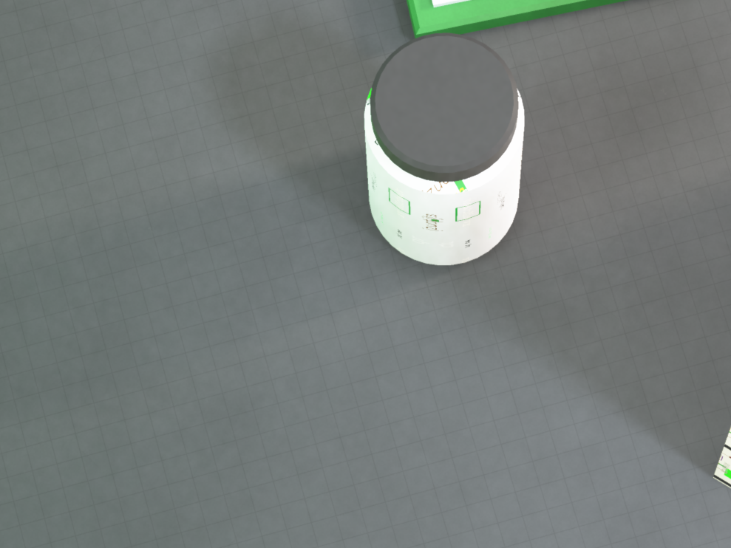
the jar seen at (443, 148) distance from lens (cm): 123
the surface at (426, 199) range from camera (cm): 125
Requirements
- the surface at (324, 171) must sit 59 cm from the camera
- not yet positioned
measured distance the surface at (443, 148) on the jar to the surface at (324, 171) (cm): 13
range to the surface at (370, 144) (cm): 125
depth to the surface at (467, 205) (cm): 126
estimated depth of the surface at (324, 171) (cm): 135
